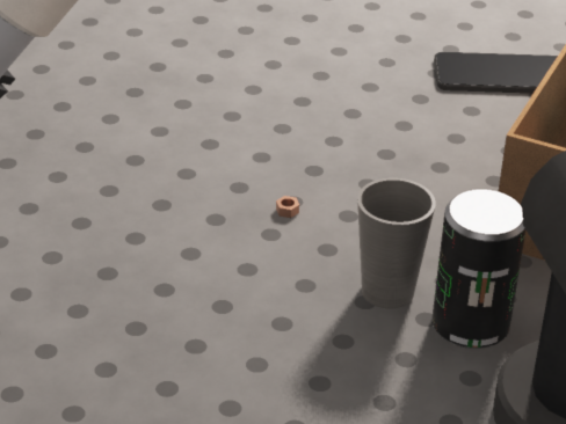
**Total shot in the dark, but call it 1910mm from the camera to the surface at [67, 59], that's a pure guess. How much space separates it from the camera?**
1585mm

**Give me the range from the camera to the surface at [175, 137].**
1473mm

